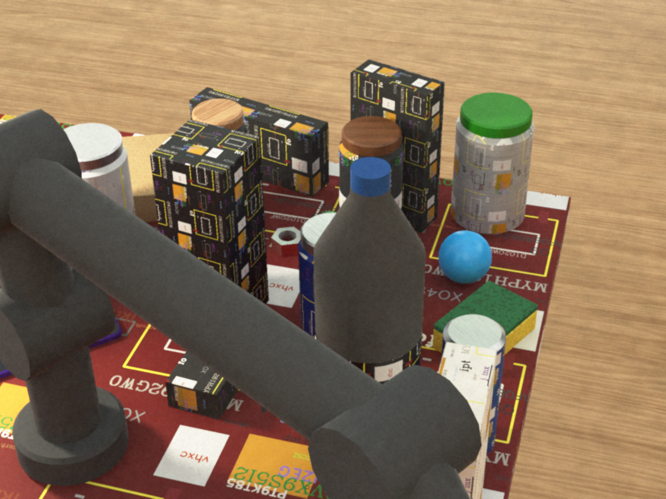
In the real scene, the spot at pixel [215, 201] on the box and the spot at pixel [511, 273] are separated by 362 millimetres, point to point.
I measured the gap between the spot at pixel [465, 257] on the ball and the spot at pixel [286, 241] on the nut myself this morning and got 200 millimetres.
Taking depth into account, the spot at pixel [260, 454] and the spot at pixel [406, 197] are 375 millimetres apart.
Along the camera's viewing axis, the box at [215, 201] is 1051 millimetres out.
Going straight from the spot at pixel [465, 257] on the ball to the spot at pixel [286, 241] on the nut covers 200 millimetres.
